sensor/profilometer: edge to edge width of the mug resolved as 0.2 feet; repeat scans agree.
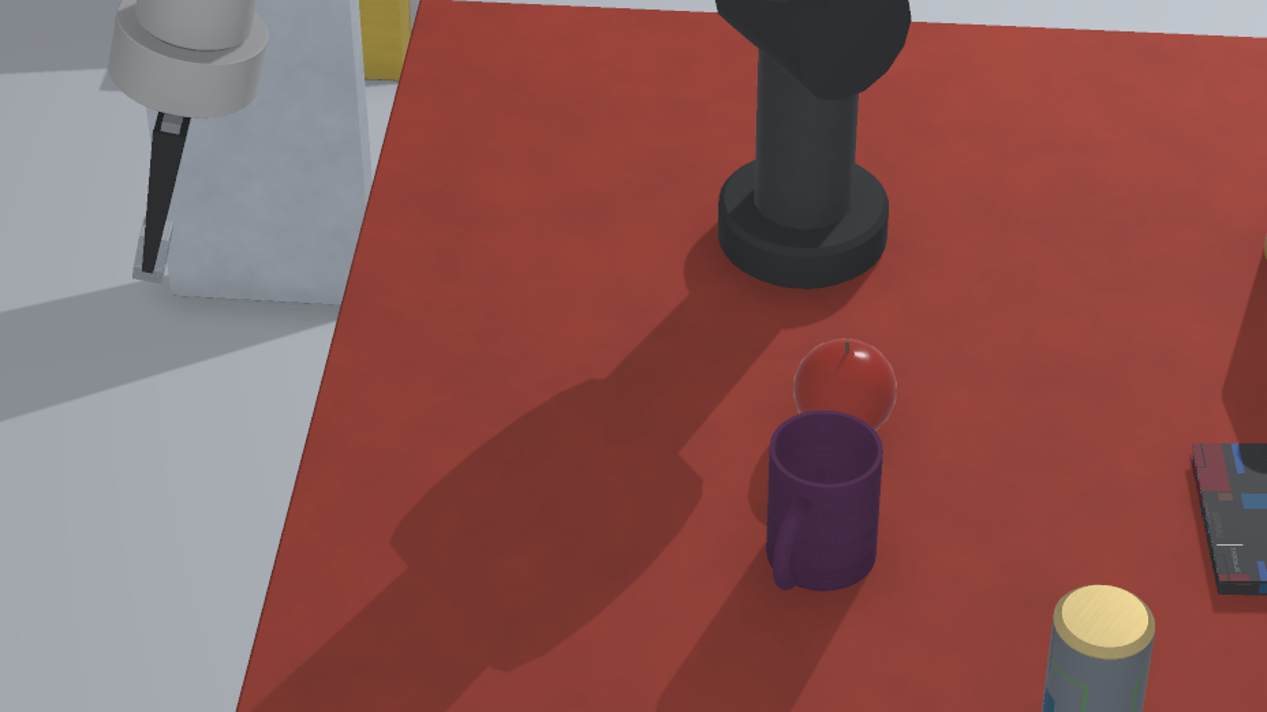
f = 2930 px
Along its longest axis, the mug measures 0.3 feet.
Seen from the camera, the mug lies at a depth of 5.2 feet.
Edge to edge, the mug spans 0.2 feet.
